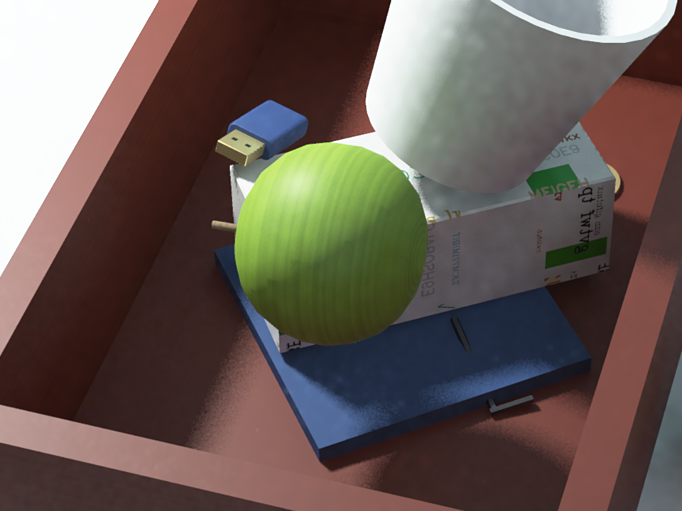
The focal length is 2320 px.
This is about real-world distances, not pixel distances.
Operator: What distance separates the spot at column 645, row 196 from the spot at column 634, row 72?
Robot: approximately 6.5 centimeters
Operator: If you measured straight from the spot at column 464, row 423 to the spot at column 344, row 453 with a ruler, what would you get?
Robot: approximately 4.2 centimeters
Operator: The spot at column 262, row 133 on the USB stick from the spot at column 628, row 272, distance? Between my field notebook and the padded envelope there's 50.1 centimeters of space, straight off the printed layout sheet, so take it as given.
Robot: approximately 13.9 centimeters
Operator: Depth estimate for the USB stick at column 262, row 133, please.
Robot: approximately 78.2 centimeters
